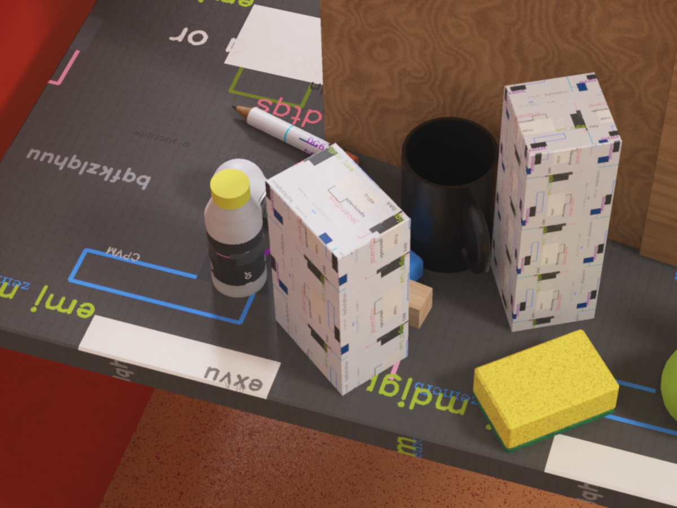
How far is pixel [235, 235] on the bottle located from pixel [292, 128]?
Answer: 0.18 m
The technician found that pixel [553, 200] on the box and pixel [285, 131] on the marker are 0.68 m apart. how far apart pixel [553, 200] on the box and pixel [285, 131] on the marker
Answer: 0.68 m
